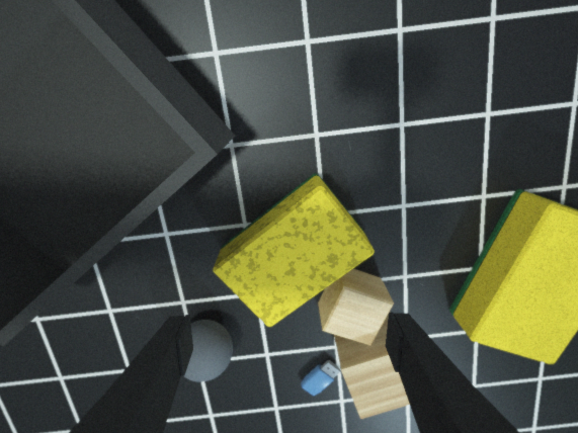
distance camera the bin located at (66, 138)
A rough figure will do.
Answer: about 24 cm
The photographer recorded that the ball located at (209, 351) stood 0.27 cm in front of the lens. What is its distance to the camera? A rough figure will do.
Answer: 0.27 cm can't be right. It looks like about 26 cm.
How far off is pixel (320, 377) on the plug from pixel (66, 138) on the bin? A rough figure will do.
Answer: about 26 cm
